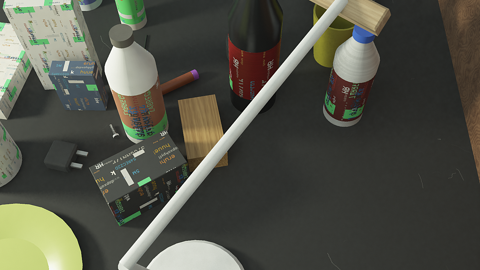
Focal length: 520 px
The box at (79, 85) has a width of 0.076 meters.
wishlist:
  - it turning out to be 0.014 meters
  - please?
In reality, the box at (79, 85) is 0.076 meters wide.
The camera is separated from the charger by 0.784 meters.
